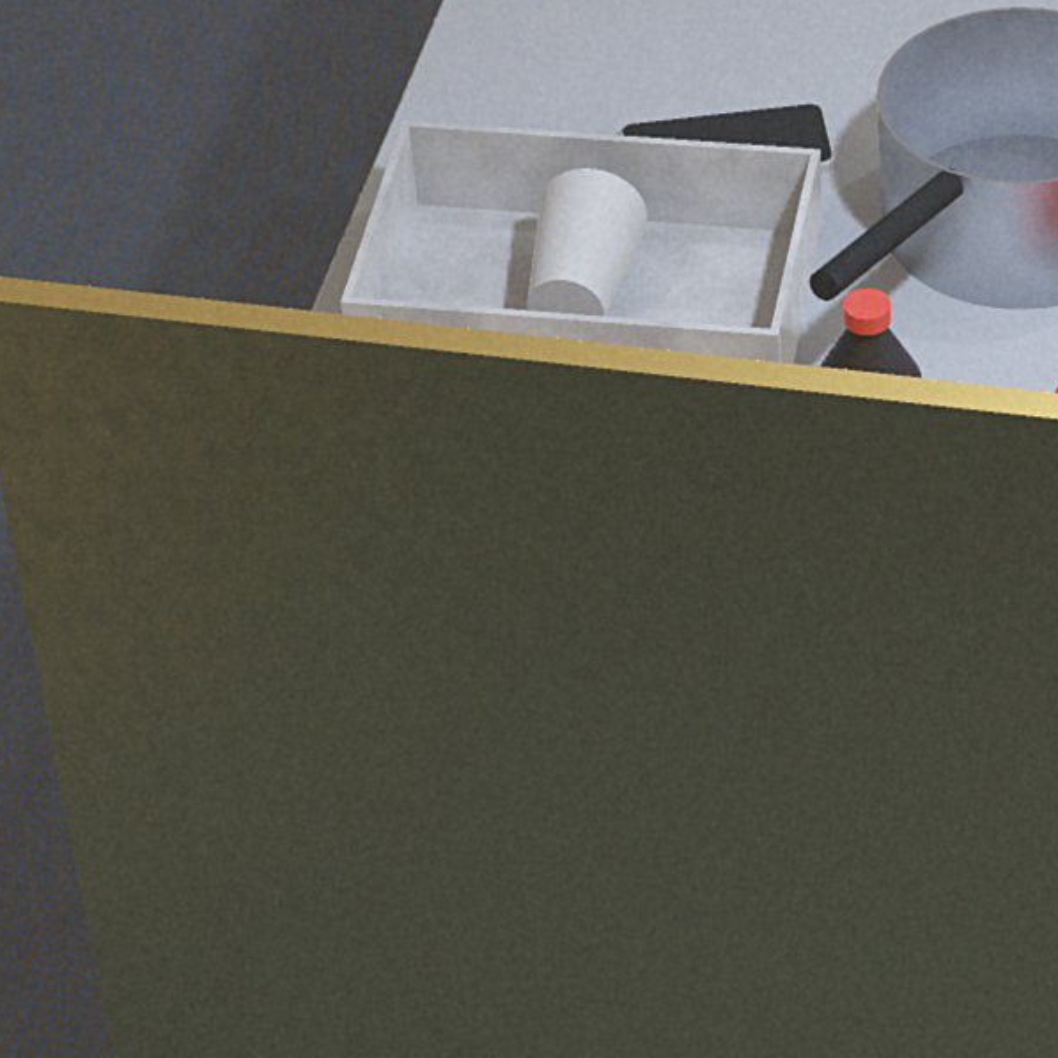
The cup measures 0.07 m across.
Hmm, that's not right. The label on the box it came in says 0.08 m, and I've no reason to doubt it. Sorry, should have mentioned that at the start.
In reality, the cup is 0.08 m wide.
